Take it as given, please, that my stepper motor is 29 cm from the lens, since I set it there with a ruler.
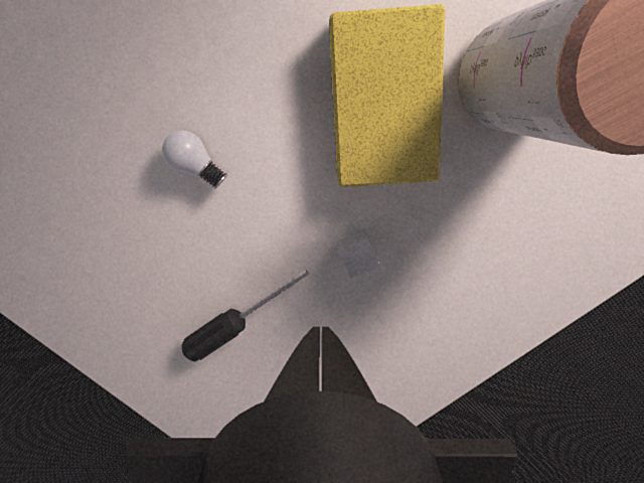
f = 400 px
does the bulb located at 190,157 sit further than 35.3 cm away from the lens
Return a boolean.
false

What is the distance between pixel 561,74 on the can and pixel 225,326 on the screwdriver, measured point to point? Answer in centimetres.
25

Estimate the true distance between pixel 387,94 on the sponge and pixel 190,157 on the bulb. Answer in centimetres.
12.5

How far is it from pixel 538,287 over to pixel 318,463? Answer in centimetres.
27.7

